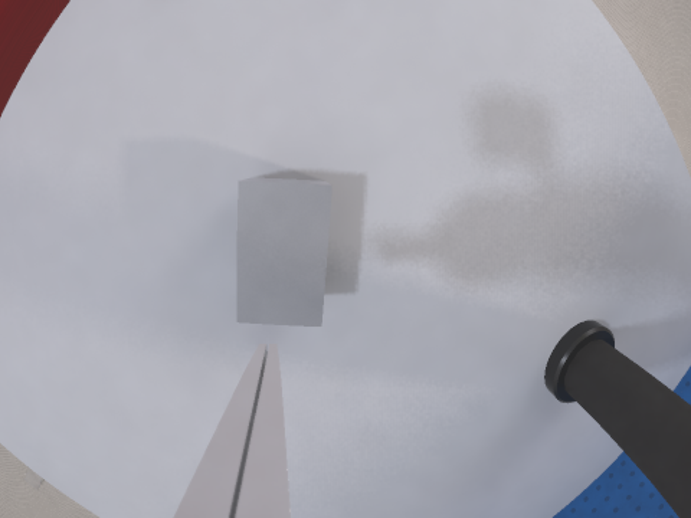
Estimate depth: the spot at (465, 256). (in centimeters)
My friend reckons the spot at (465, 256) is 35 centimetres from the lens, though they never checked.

About 27.2 centimetres

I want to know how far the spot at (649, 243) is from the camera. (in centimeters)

About 30 centimetres

